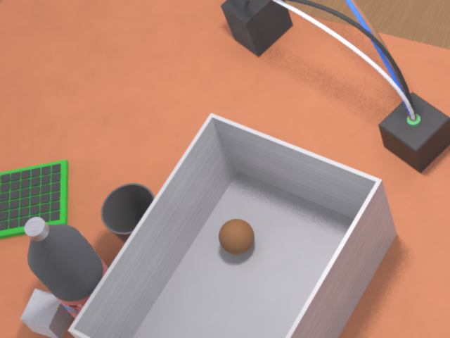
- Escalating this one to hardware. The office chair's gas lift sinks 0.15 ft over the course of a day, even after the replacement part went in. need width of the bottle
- Approx. 0.3 ft
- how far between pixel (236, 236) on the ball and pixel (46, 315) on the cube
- Approx. 1.1 ft
